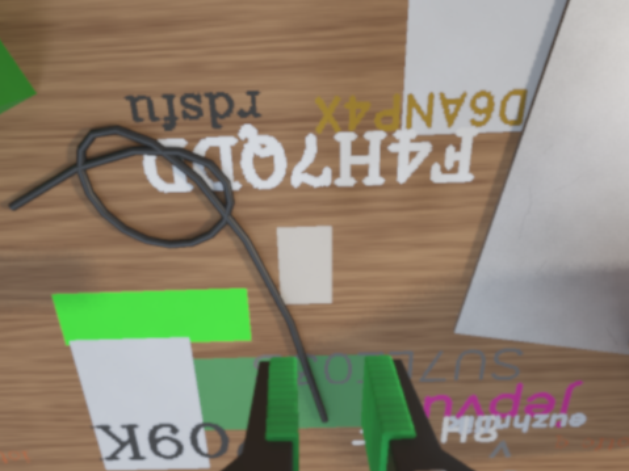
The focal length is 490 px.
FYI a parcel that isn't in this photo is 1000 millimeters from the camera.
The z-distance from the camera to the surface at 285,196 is 181 millimeters.
